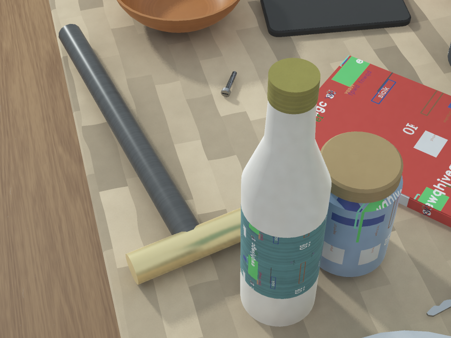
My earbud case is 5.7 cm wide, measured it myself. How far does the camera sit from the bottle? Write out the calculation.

Real size ~ 5.8 cm
Edge pixels: (241, 191), (330, 192)
Size in pixels = sqrt((330 - 241)**2 + (192 - 191)**2) = 89 px
Focal length ~ 760 px
Depth = focal length * real size / size in pixels = 760 * 5.8 / 89 = 49.5 cm
